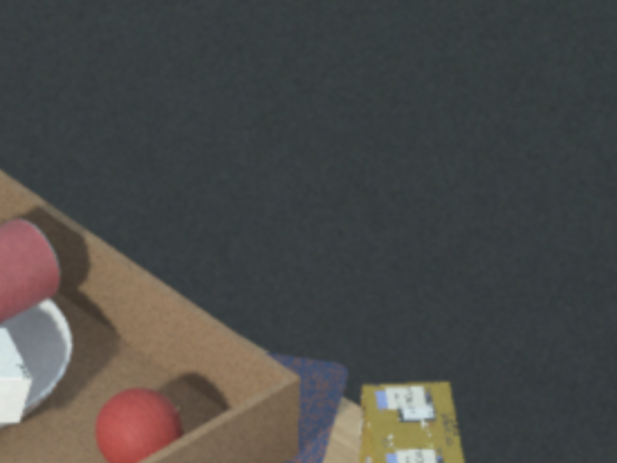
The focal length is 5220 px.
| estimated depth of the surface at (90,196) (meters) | 5.3 |
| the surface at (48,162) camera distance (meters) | 5.4 |
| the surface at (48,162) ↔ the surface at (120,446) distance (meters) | 1.5 |
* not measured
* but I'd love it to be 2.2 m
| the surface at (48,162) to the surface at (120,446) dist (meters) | 1.5 |
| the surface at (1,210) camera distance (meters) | 4.1 |
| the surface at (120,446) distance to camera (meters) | 3.9 |
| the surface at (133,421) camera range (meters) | 3.8 |
